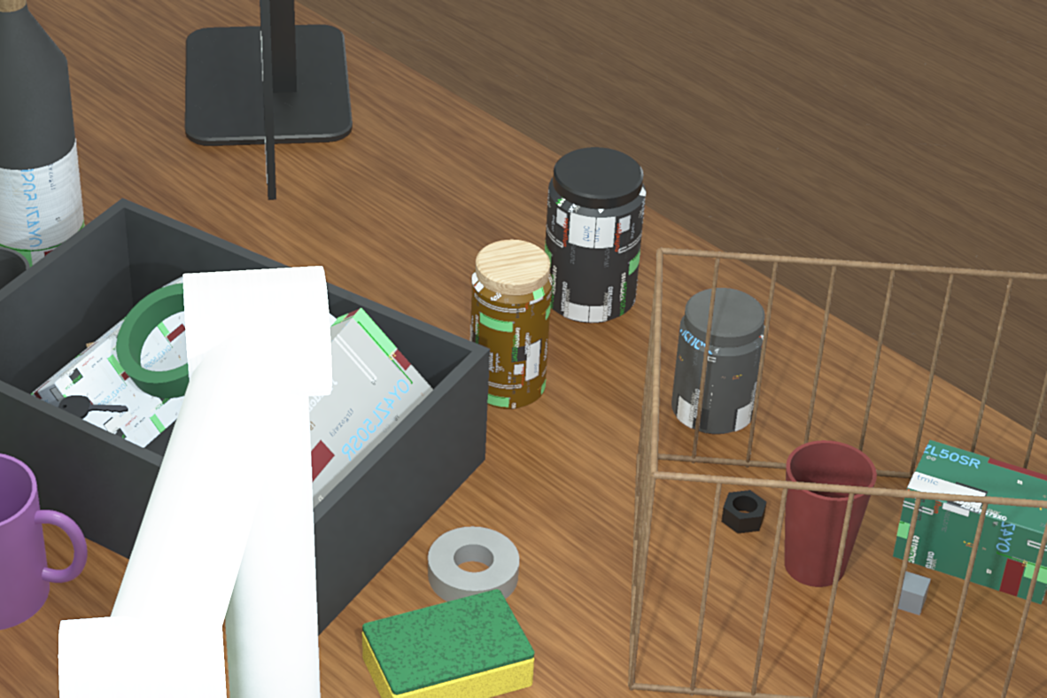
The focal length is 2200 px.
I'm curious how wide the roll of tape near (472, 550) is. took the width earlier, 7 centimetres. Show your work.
Actual size ~ 7.0 cm (from the question)
So the width is 7.0 cm.
